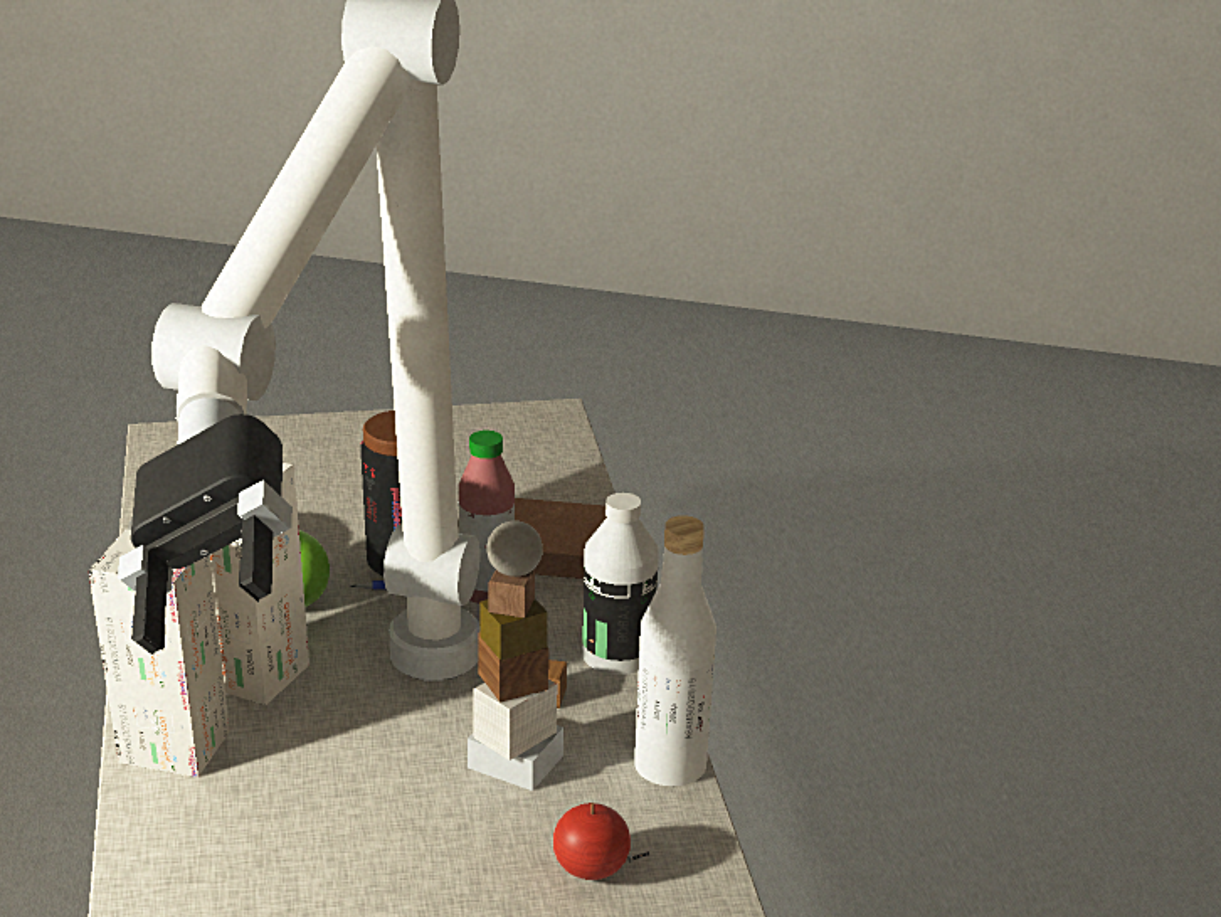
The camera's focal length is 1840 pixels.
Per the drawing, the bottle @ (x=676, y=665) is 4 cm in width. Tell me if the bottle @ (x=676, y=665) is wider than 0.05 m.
No

